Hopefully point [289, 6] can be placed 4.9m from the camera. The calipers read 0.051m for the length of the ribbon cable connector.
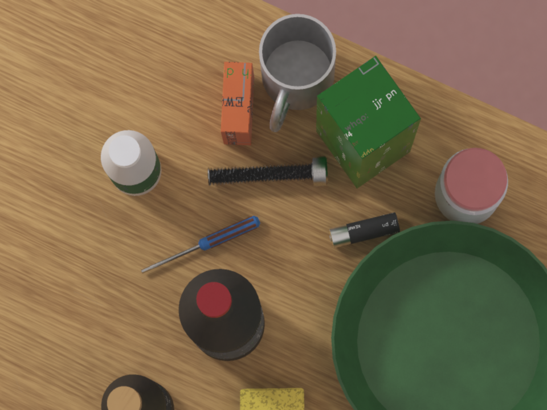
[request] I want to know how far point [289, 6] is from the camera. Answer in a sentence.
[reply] Seen from the camera, point [289, 6] lies at a depth of 2.79m.
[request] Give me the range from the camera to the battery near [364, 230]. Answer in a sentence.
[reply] The camera is separated from the battery near [364, 230] by 2m.
